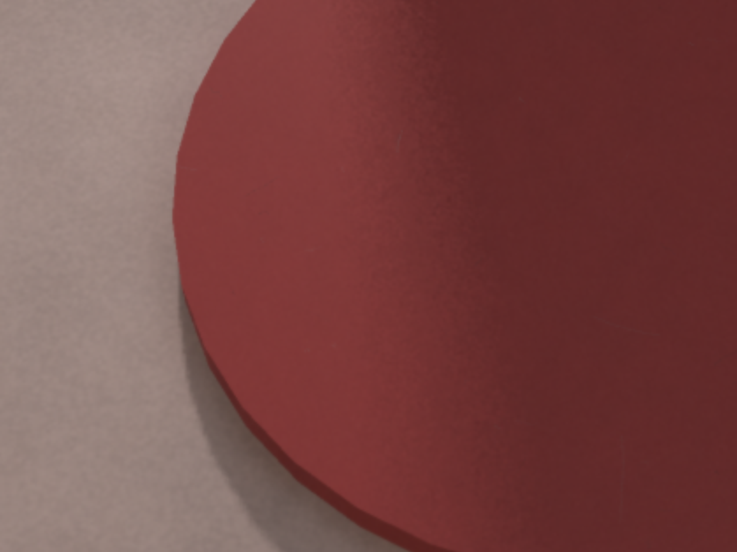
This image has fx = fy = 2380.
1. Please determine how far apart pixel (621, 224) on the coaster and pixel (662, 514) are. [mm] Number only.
34
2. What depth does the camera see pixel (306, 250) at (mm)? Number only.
249
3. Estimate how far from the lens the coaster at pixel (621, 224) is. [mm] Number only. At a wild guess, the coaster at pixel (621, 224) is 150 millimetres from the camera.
249
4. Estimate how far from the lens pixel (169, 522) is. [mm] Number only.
237
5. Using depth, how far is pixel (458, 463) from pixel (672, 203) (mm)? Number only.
38
